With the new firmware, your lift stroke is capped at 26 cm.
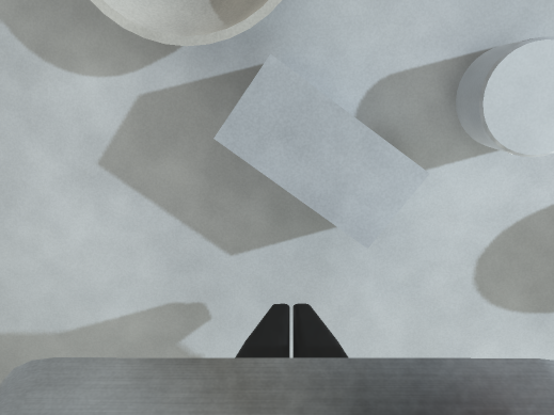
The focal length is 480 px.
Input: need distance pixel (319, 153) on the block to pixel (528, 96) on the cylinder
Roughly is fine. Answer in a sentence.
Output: I get 7 cm.
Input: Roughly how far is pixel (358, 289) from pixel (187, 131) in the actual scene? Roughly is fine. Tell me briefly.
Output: Roughly 9 cm.
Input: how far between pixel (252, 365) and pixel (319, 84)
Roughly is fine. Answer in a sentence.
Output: I'd say 11 cm.
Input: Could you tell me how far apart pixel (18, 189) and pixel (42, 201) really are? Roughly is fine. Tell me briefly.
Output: Close to 1 cm.
